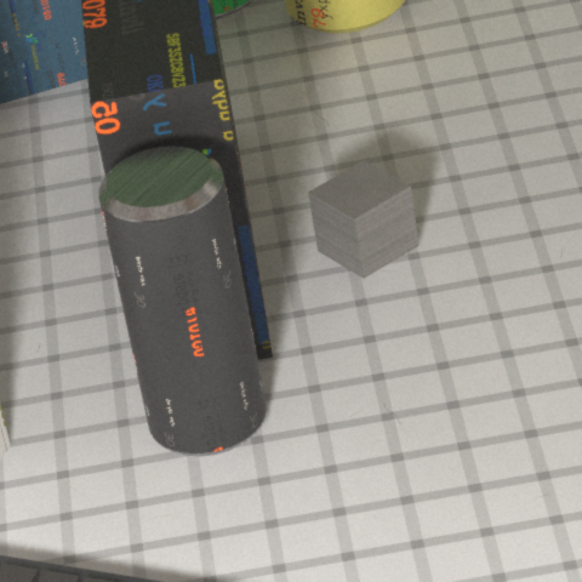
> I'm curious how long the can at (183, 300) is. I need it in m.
0.14
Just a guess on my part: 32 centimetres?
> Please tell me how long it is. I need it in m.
0.14
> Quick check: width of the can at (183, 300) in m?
0.05
